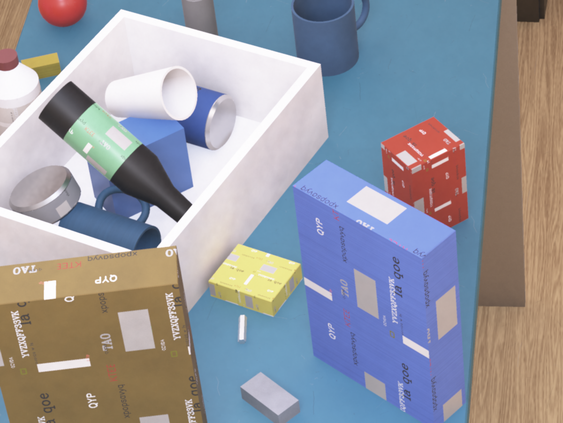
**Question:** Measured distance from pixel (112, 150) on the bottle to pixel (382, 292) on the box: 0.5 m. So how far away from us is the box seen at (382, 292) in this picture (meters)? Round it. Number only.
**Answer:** 2.7

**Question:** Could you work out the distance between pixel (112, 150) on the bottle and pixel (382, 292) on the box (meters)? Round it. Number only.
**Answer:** 0.5

